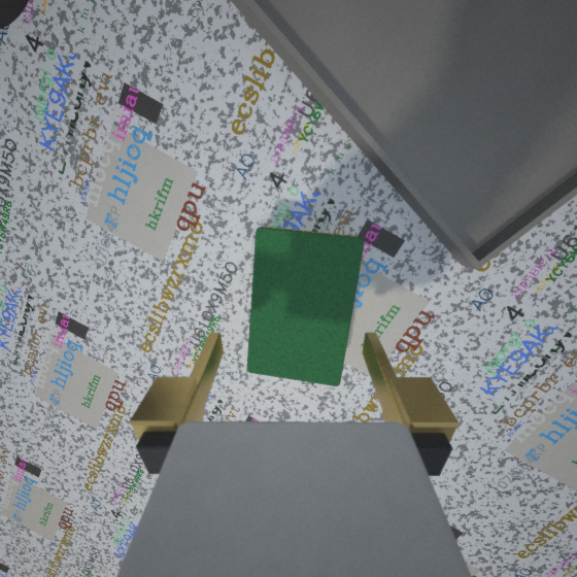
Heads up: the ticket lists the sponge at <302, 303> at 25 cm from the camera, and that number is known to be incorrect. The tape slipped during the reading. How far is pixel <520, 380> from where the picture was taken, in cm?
Looks like 17.6 centimeters.
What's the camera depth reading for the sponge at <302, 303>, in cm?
It's about 15.3 centimeters away.
